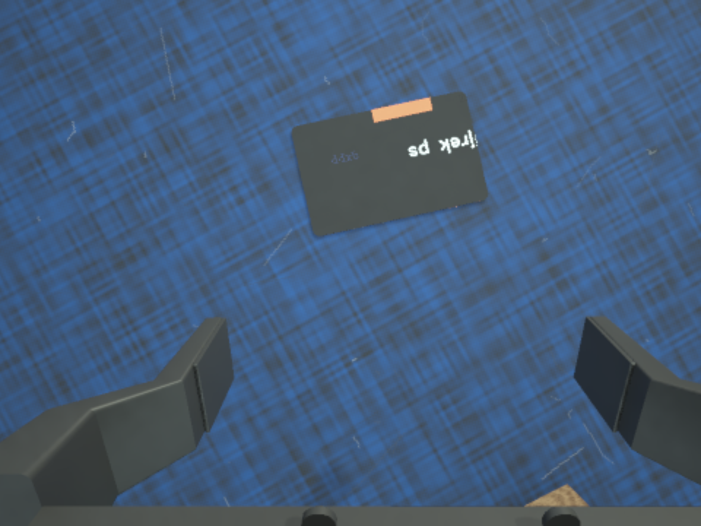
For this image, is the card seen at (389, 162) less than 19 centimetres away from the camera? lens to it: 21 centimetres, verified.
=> No.
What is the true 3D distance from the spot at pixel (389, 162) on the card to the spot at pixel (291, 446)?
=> 14 centimetres.
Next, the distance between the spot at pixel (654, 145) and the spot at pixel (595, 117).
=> 3 centimetres.
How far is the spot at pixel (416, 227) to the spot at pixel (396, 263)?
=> 2 centimetres.
